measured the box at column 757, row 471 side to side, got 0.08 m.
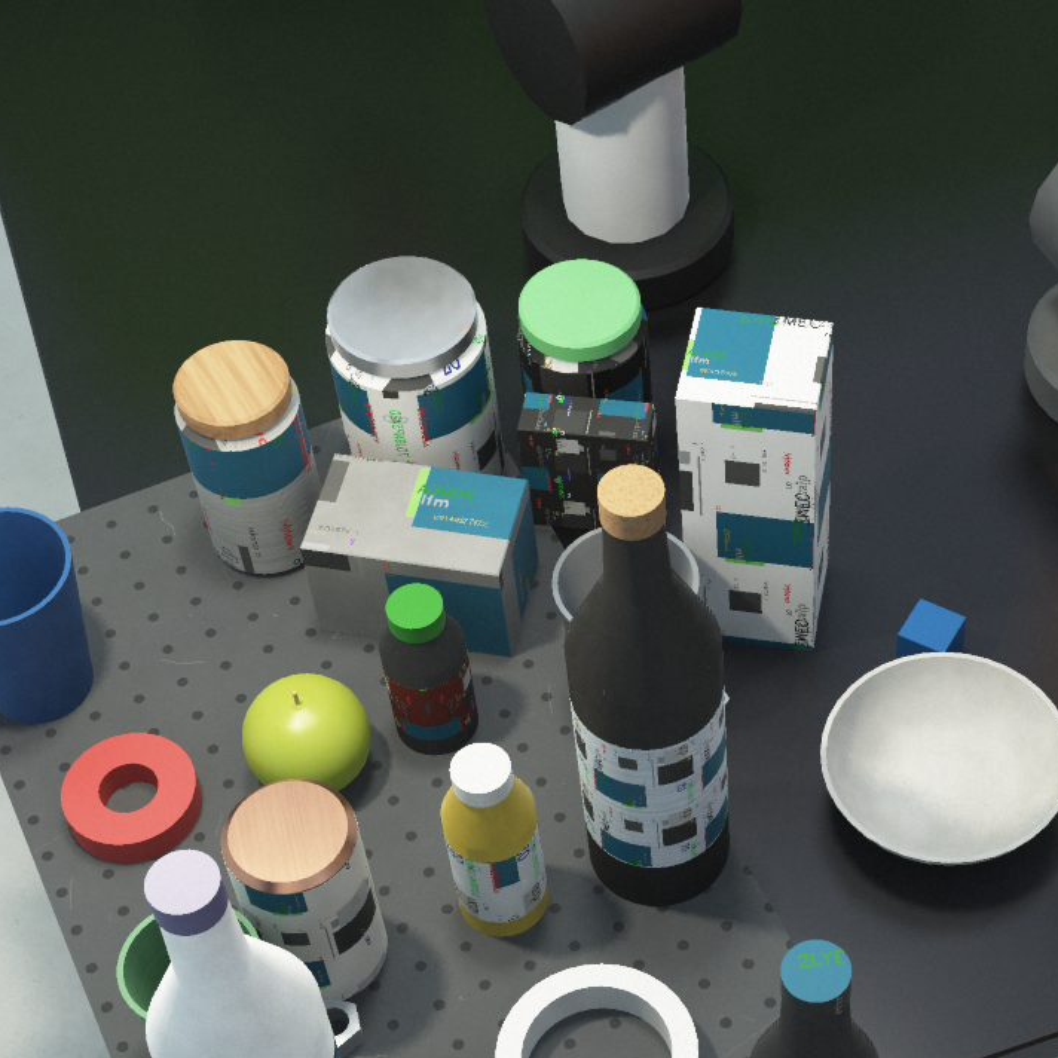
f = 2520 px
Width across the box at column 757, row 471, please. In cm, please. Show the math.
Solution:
Real span = 8.0 cm (as stated)
So the width is 8.0 cm.
